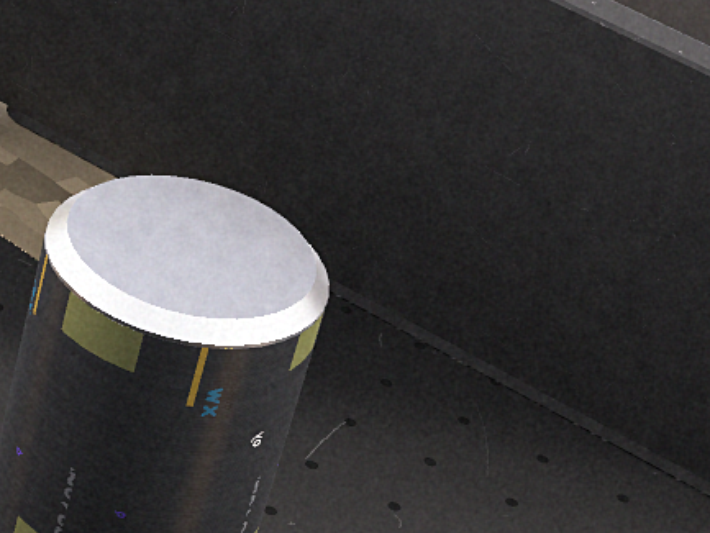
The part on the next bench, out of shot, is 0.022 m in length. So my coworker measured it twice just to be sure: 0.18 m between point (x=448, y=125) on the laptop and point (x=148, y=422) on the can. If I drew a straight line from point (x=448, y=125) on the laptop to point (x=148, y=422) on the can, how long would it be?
0.18 m
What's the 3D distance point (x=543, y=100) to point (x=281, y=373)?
0.138 m
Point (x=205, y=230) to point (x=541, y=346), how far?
0.223 m
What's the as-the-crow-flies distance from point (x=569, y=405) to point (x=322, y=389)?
0.091 m
